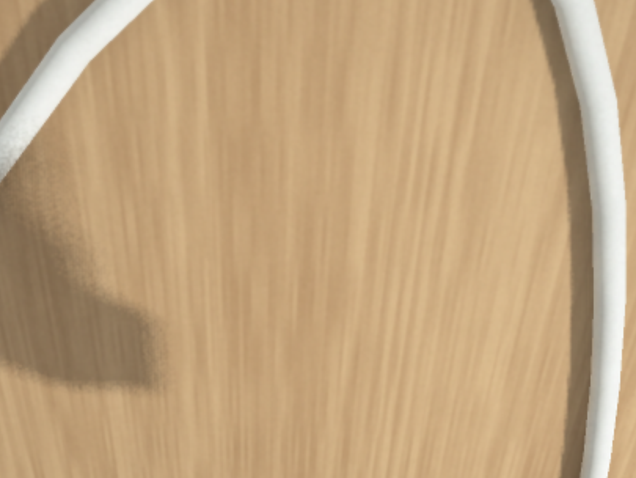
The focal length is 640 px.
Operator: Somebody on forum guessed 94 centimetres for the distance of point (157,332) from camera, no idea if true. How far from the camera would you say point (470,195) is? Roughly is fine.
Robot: 12 centimetres
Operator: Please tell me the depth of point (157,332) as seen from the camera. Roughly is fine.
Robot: 14 centimetres
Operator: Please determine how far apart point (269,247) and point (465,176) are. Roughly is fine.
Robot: 4 centimetres
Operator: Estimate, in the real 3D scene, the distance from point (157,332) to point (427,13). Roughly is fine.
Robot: 8 centimetres
